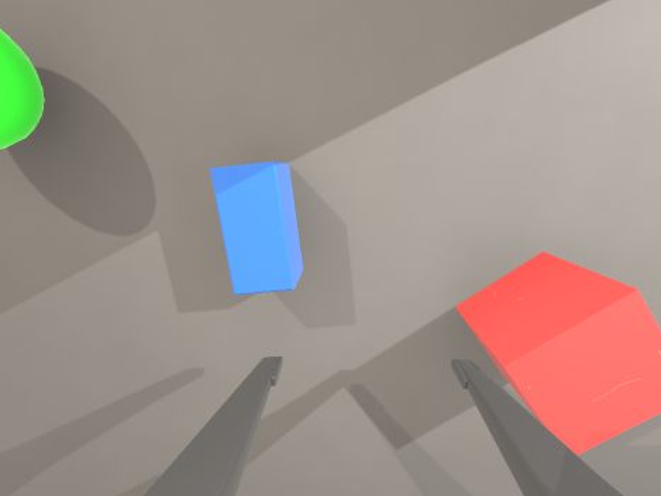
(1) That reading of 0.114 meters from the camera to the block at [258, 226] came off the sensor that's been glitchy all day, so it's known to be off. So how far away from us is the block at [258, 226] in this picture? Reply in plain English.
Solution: The block at [258, 226] sits about 0.128 meters away.
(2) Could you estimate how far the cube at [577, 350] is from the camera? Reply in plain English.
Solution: The cube at [577, 350] sits about 0.111 meters away.
